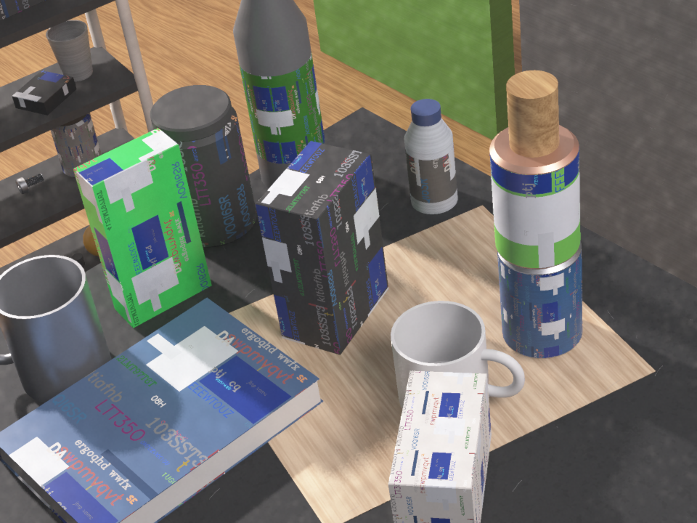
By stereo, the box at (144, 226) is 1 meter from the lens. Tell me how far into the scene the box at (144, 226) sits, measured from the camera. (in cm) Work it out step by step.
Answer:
Distance from the camera: about 100.0 cm (your figure)
Answer: 100.0 cm
